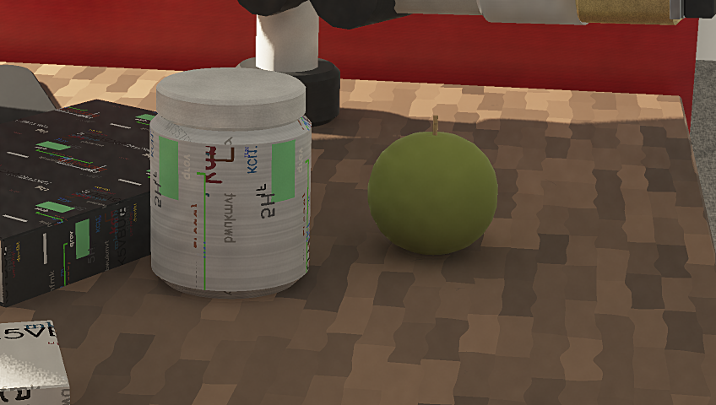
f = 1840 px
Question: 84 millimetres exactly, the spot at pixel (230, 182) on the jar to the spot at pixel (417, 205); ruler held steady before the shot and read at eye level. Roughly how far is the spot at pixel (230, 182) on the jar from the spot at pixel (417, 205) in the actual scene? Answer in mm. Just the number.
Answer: 84

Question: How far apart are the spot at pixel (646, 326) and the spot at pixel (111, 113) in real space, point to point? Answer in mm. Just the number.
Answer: 289

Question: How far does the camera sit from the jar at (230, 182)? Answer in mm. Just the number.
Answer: 661

